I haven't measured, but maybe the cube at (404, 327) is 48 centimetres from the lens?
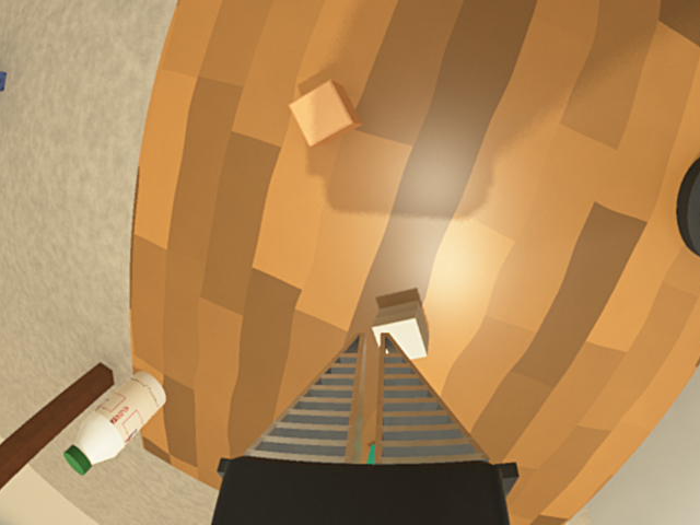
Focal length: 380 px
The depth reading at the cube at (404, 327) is 26.2 centimetres.
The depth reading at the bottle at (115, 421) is 32.3 centimetres.
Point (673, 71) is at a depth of 18.2 centimetres.
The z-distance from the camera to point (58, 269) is 167.4 centimetres.
